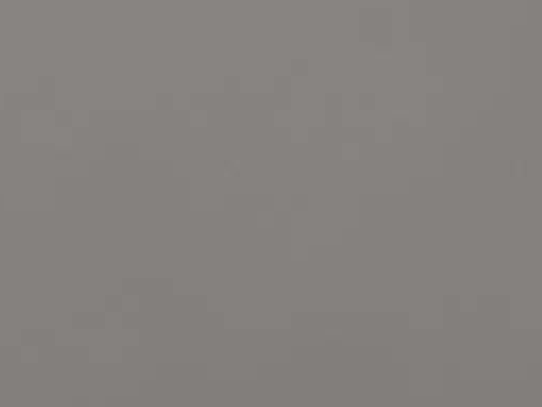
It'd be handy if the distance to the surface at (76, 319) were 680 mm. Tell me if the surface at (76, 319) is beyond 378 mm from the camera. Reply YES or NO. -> NO
